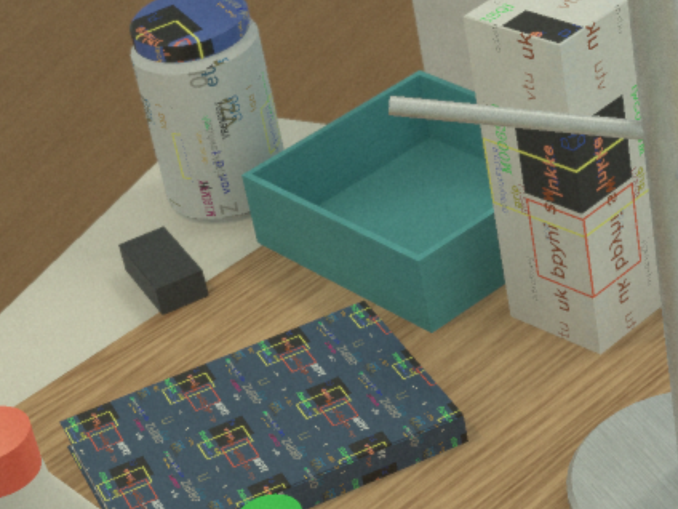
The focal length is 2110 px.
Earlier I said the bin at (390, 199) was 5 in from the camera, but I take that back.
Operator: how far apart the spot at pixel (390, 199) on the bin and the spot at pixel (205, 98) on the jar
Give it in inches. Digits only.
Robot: 5
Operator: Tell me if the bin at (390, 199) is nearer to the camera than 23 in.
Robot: No
